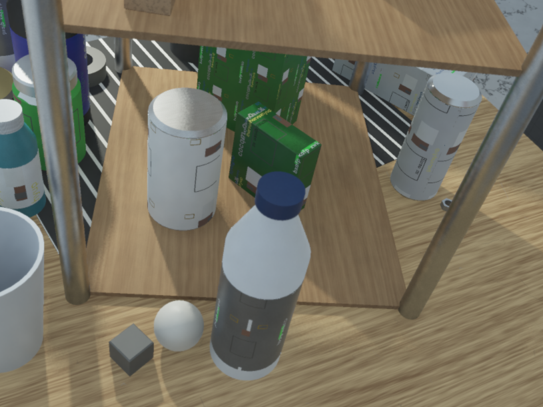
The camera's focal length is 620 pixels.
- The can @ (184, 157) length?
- 5.2 inches
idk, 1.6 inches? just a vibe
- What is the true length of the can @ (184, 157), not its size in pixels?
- 5.2 inches
